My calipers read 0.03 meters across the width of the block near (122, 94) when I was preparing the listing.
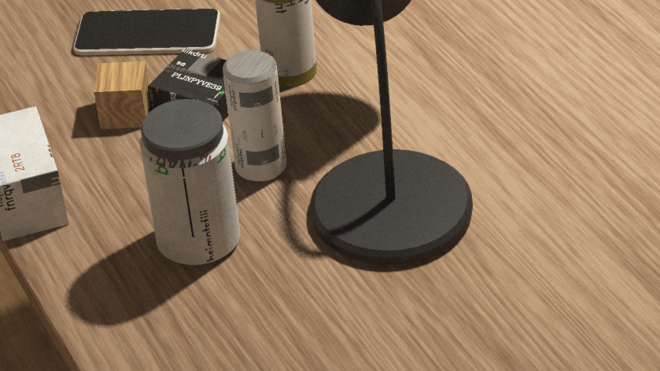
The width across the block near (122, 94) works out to 0.03 meters.
